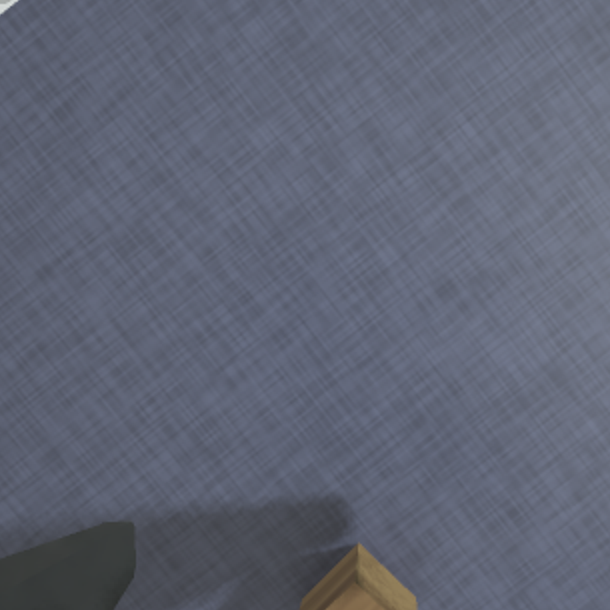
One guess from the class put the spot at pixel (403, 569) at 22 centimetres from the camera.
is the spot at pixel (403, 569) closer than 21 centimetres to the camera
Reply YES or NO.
YES
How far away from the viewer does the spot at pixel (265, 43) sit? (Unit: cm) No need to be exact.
17
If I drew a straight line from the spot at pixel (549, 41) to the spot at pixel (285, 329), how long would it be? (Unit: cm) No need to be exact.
10
